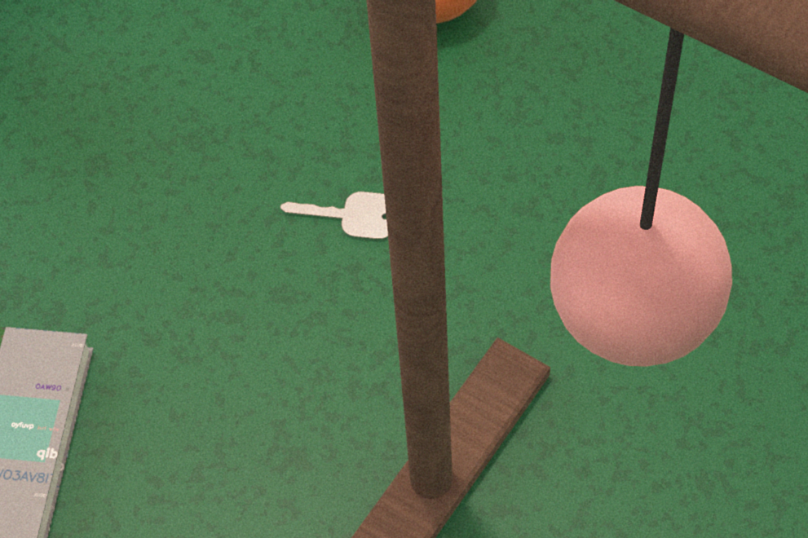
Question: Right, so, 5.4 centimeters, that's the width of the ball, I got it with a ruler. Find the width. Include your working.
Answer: True size = 5.4 cm (given)
There's nothing to calculate: the width is 5.4 cm.
